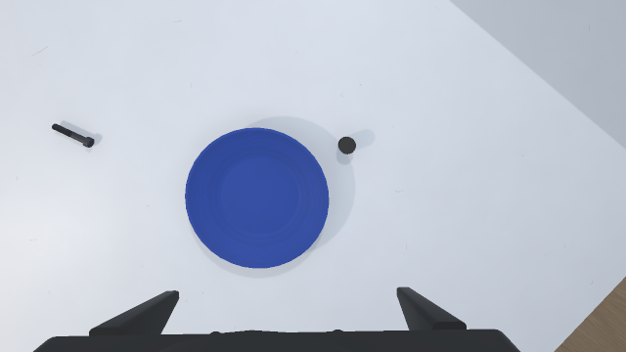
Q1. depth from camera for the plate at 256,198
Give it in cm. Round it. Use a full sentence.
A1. Along the camera's viewing axis, the plate at 256,198 is 44 centimetres out.

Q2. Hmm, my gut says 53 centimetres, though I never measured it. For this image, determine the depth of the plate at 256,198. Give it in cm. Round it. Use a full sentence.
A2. The z-distance from the camera to the plate at 256,198 is 44 centimetres.

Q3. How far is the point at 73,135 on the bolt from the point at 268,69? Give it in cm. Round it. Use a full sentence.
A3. The segment joining the point at 73,135 on the bolt and the point at 268,69 has a length of 25 centimetres.

